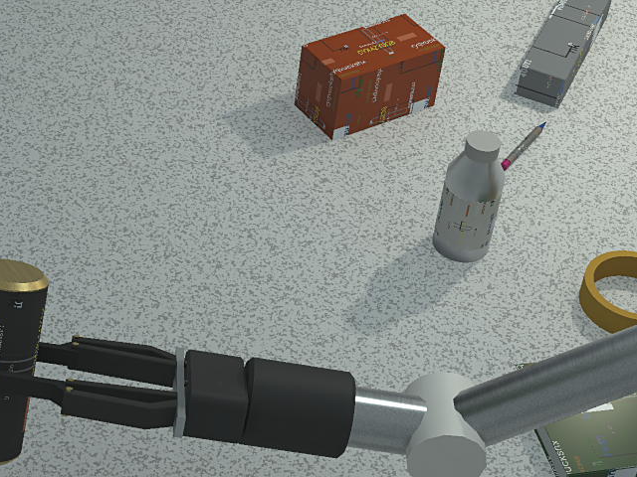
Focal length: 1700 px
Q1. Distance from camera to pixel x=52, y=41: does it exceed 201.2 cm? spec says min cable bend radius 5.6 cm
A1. no

